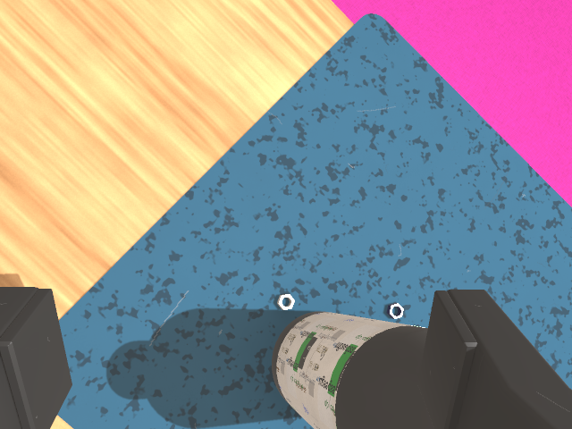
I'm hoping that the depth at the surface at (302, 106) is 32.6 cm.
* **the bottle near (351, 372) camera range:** 18.6 cm
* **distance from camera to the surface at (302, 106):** 33.7 cm
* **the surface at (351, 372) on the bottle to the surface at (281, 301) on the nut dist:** 12.6 cm
